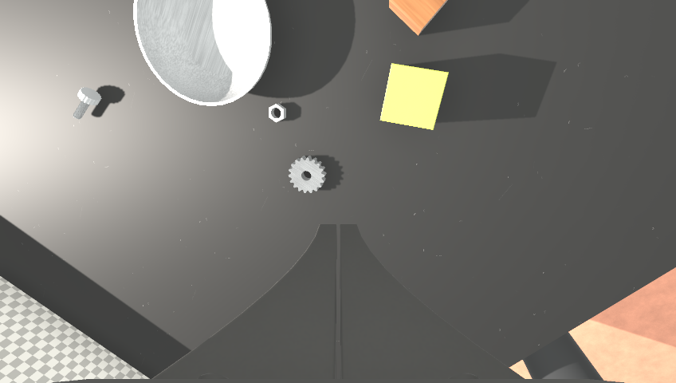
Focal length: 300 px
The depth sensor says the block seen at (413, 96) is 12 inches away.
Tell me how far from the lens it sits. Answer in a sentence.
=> It's 12 inches.
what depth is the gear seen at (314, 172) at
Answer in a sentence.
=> That's 16 inches.
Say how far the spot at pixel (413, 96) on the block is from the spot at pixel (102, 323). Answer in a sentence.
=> It comes to 28 inches.
